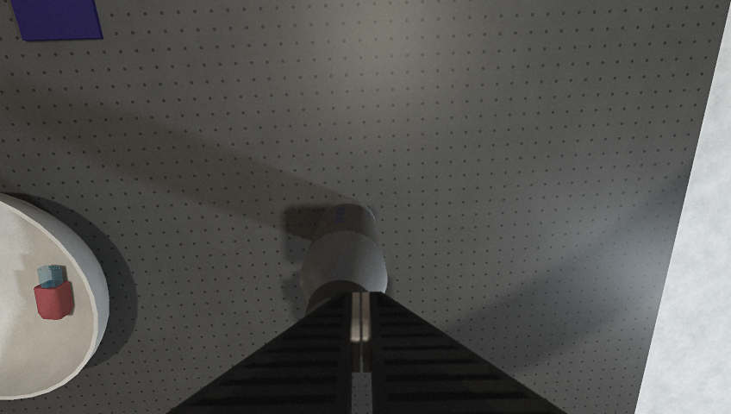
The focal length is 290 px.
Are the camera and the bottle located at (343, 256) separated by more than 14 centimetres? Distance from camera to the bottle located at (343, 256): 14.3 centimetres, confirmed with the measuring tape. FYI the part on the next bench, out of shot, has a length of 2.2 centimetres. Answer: yes
